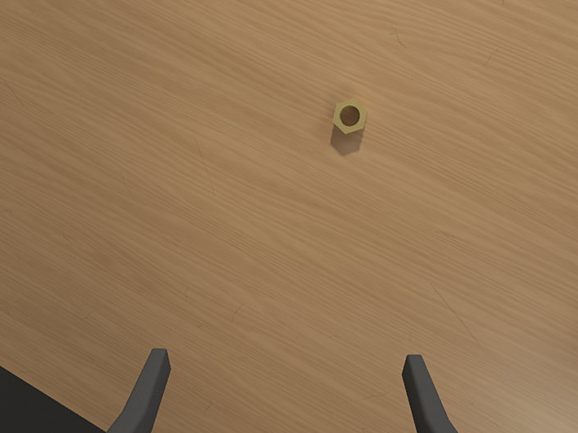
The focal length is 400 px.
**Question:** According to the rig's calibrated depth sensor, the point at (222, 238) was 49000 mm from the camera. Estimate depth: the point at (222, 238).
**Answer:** I think there's been a mix-up: it looks like 241 mm, not 49000 mm.

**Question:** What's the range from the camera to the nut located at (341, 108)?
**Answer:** 204 mm from the camera.

